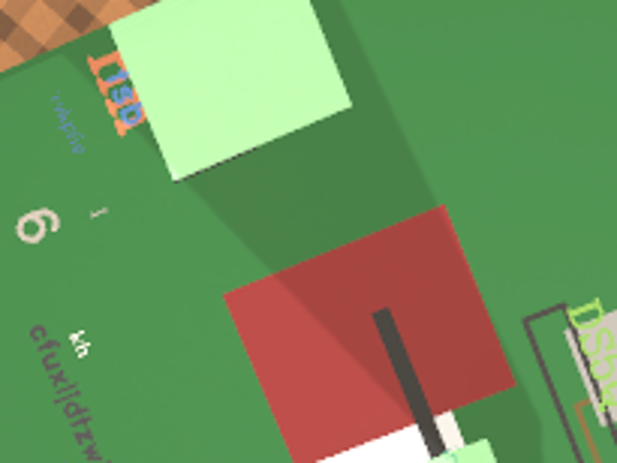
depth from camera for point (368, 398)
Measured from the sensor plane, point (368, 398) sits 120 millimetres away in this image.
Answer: 120 millimetres
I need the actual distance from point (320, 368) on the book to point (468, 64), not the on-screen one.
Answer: About 37 millimetres
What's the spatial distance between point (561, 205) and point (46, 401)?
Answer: About 62 millimetres
